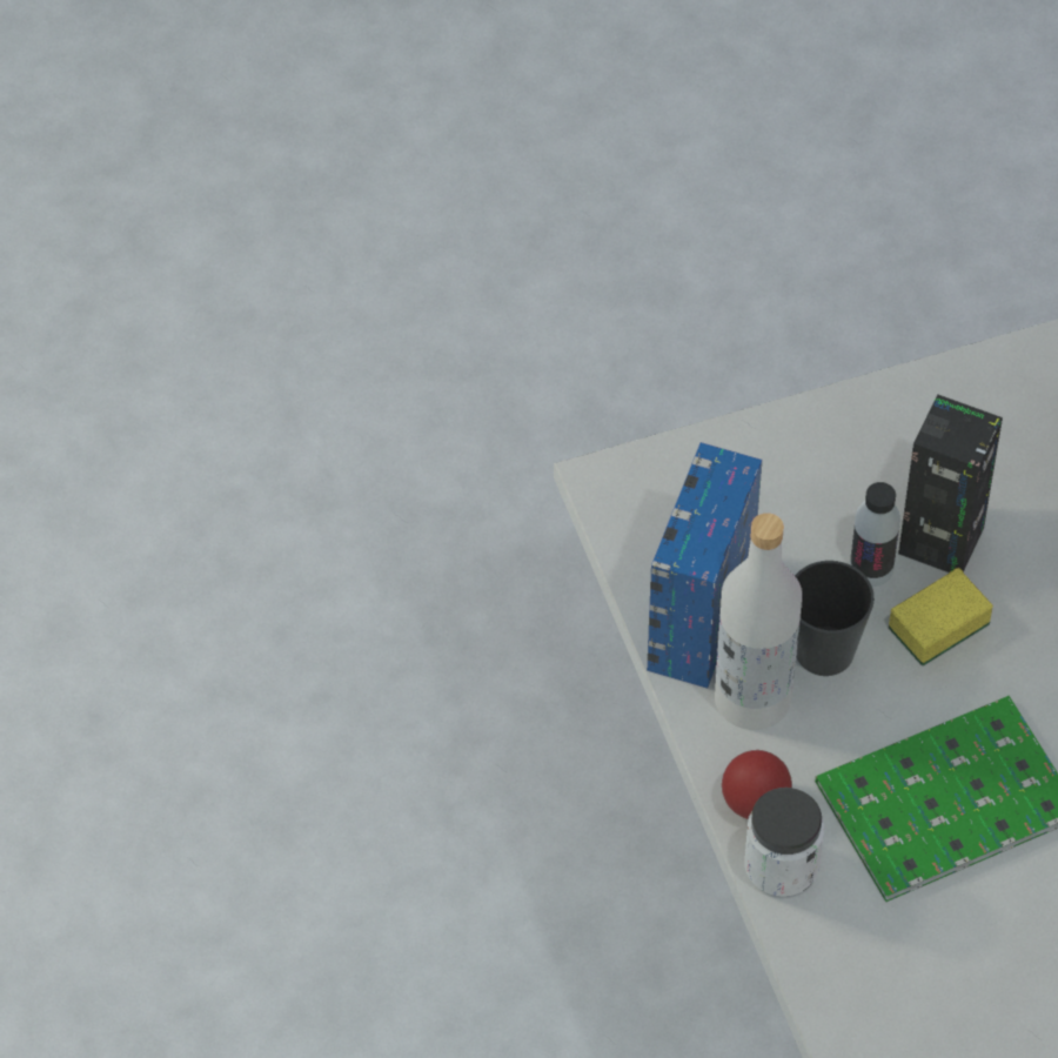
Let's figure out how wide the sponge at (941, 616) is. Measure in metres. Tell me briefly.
I'd estimate 0.06 m.
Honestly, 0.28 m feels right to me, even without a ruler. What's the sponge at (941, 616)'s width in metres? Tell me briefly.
0.06 m
